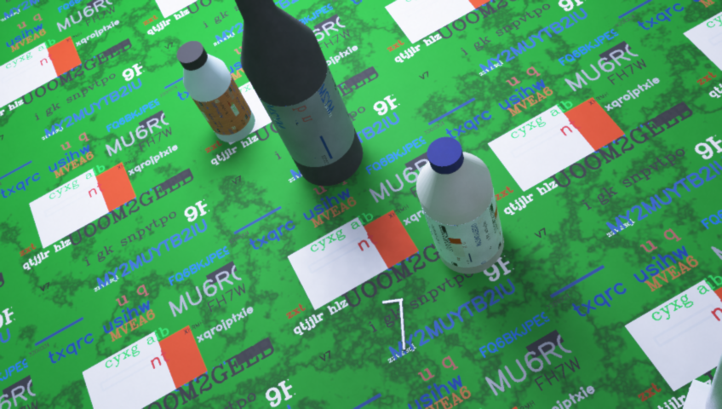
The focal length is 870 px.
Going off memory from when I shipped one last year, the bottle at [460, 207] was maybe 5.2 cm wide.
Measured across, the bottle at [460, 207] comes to 6.6 cm.
